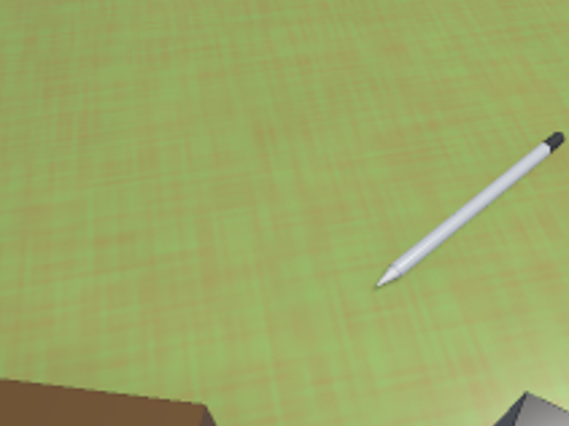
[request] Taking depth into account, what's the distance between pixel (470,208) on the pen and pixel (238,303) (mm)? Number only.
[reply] 116
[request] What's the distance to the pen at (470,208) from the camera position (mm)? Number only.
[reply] 253
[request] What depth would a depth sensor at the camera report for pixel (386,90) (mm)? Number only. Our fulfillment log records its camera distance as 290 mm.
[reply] 290
